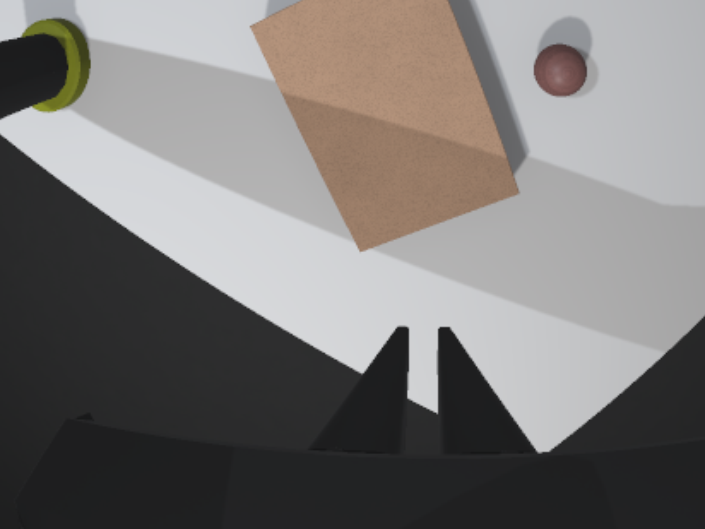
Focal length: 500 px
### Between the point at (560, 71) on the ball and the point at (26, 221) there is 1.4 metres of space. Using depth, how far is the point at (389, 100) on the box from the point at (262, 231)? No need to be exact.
It comes to 0.17 metres.

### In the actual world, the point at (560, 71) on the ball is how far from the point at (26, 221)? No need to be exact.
It comes to 1.4 metres.

